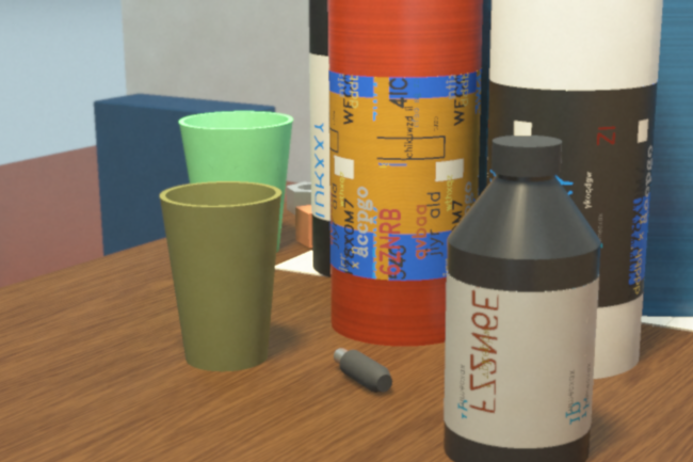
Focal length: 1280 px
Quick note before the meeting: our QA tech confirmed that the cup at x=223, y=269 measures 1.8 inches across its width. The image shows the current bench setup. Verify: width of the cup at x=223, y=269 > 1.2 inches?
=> yes
